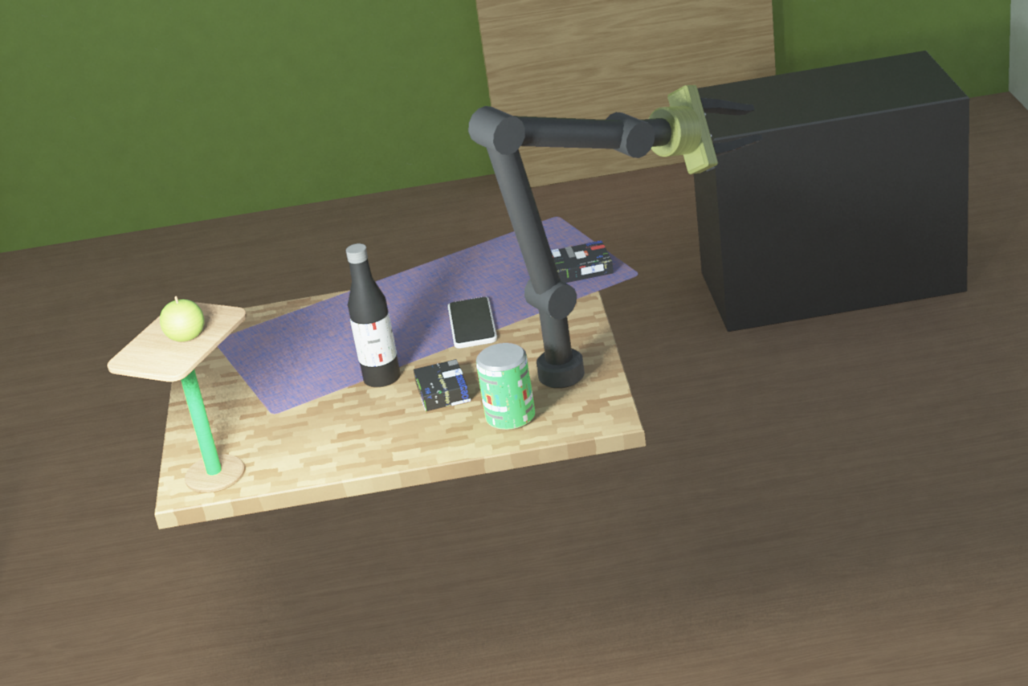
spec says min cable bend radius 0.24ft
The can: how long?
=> About 0.4ft.
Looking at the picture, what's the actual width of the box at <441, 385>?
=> About 0.2ft.
